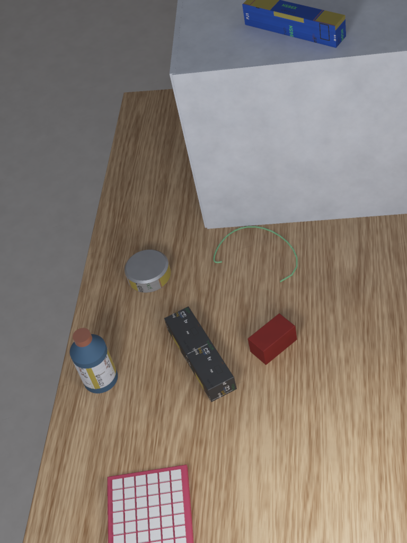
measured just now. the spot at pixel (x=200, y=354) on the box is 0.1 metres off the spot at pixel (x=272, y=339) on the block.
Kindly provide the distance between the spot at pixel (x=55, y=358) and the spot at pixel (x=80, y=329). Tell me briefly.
0.93 metres

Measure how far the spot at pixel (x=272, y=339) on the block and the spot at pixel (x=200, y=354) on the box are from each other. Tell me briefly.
The stated value is 0.1 metres.

